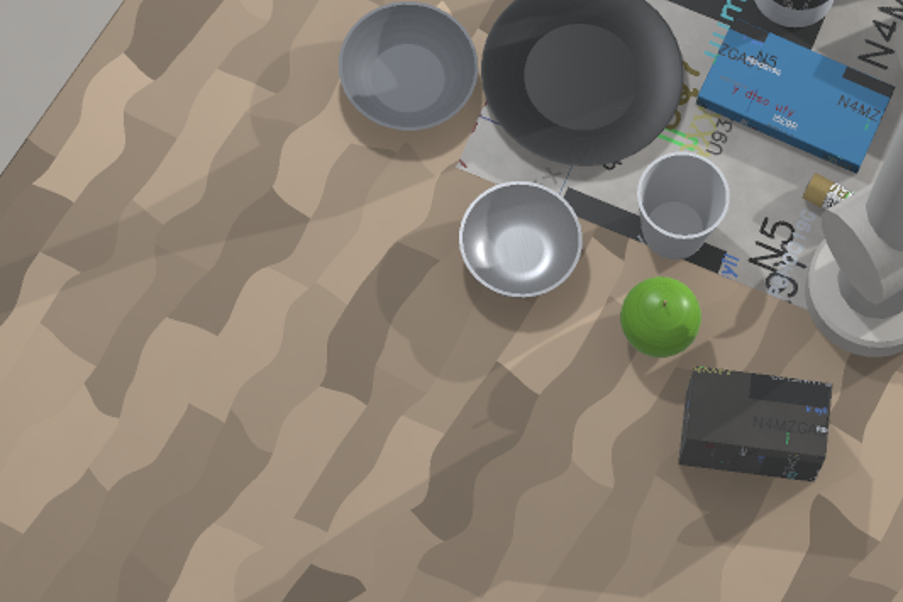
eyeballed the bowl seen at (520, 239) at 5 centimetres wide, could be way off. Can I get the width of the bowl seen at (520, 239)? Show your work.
Distance from the camera ≈ 323.2 cm
Opposite edges: (478, 197), (562, 281)
Apparent size = sqrt((562 - 478)^2 + (281 - 197)^2) = 119 px
Focal length ≈ 3680 px
Actual size = distance from the camera * apparent size / focal length = 323.2 * 119 / 3680 = 10.5 cm
